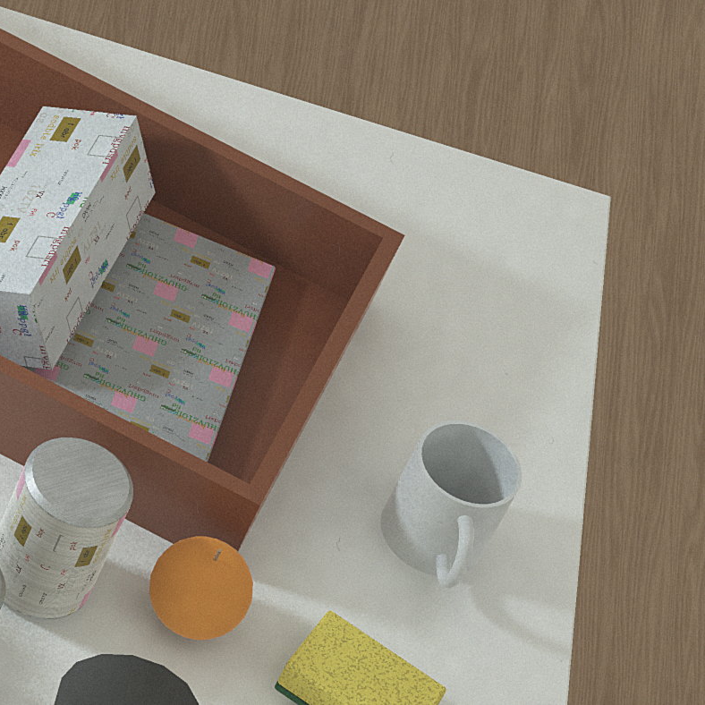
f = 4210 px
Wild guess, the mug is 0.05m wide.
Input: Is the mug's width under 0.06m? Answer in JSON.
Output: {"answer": false}
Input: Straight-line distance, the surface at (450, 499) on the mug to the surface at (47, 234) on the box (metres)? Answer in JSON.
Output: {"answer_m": 0.33}
